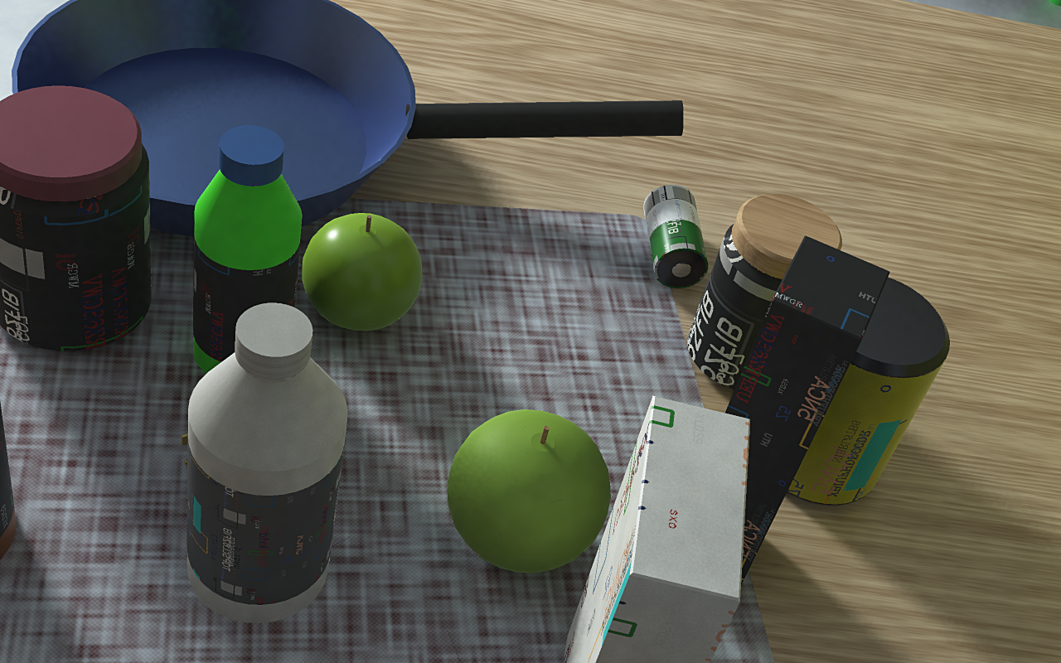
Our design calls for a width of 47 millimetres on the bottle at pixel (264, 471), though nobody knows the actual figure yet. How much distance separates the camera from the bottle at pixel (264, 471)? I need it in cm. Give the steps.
Real span: about 6.3 cm
Edge pixels: (187, 453), (340, 472)
Span in the image = sqrt((340 - 187)^2 + (472 - 453)^2) = 154 px
Focal length: about 1380 px
Depth = focal length * real span / span in the image = 1380 * 6.3 / 154 = 56.5 cm
